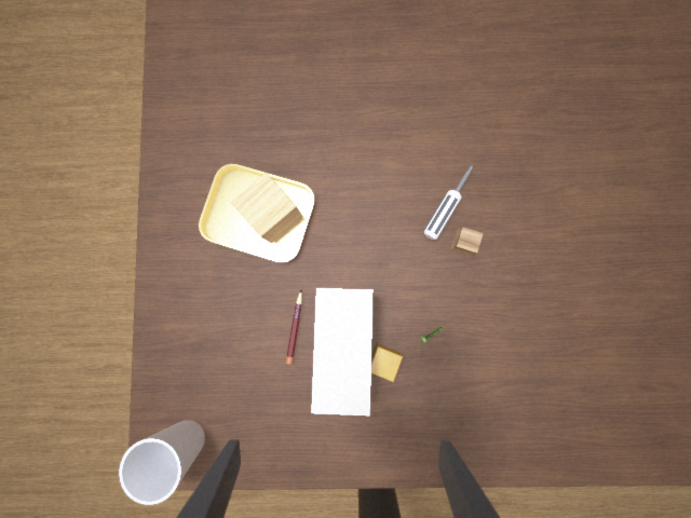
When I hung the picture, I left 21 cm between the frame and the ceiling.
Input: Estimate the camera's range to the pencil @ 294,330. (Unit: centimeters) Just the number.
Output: 44.4
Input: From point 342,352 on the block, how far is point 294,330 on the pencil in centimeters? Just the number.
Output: 11.2
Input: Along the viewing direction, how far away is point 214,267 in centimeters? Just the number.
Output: 46.4
